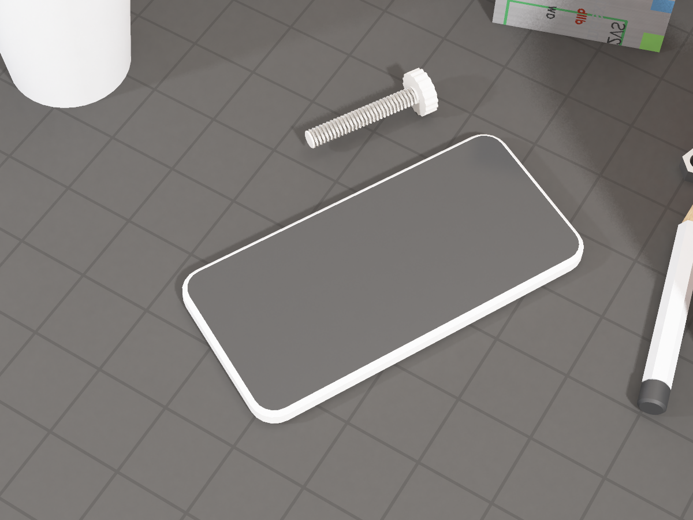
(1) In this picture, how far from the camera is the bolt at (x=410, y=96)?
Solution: roughly 23.3 in
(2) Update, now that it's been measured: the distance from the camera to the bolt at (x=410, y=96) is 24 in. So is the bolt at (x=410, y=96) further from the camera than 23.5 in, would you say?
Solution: yes
